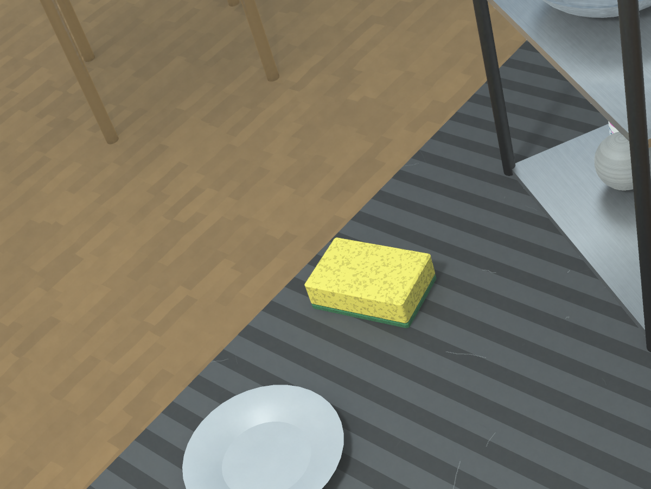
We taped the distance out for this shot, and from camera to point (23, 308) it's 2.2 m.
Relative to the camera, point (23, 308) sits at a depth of 2.2 m.
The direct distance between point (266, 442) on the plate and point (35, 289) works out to 1.33 m.
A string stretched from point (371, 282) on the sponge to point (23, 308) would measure 1.28 m.
